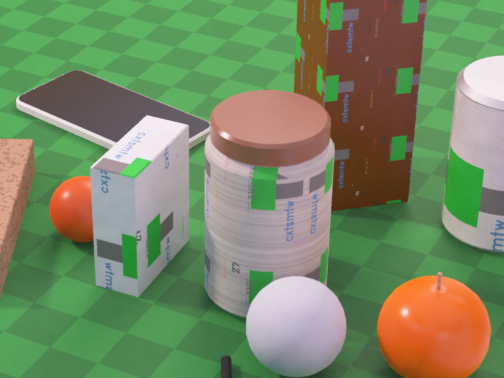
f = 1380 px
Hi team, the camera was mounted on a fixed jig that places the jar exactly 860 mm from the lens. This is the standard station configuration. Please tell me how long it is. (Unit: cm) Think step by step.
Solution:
Distance = 86.0 cm (your figure)
Endpoints: (268, 284), (270, 90)
Size in the image = sqrt((270 - 268)^2 + (284 - 90)^2) = 194 px
Real size = distance * size in the image / focal length = 86.0 * 194 / 1380 = 12.1 cm
